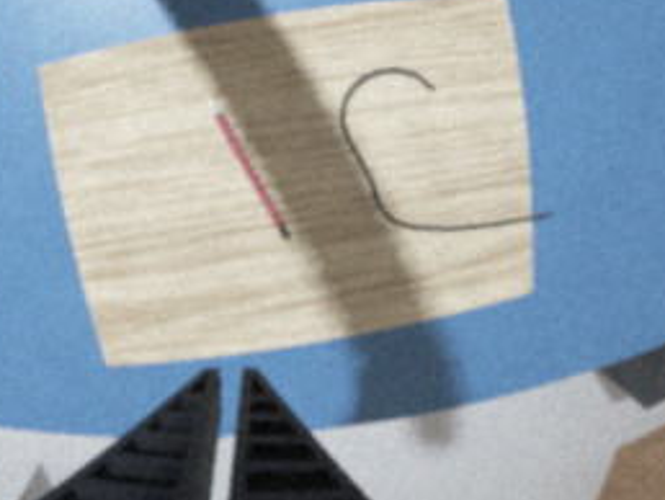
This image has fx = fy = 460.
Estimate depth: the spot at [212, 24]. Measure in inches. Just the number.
14
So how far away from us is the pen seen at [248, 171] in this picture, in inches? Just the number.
15.3
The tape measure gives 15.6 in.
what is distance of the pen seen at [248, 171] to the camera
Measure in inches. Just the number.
15.6
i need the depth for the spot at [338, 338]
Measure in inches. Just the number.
18.4
